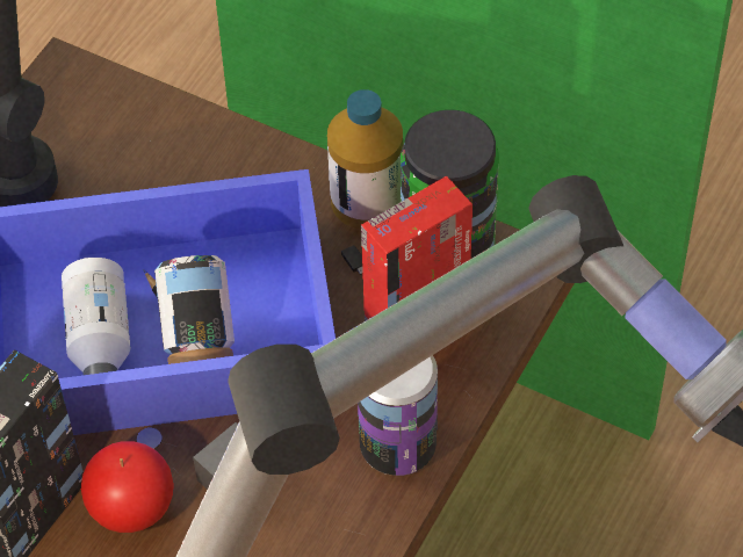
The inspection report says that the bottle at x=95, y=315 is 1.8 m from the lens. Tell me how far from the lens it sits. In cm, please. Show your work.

Depth = 180.0 cm, as given
Answer: 180.0 cm
